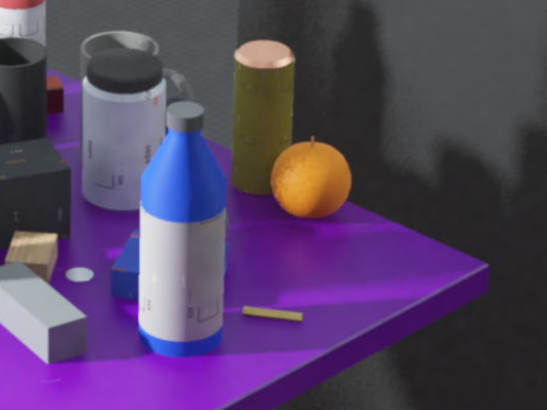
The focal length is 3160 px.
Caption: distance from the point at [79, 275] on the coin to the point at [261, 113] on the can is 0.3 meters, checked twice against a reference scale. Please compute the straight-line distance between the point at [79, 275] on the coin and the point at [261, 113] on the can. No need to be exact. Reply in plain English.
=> As the crow flies, the point at [79, 275] on the coin to the point at [261, 113] on the can is 0.3 meters.
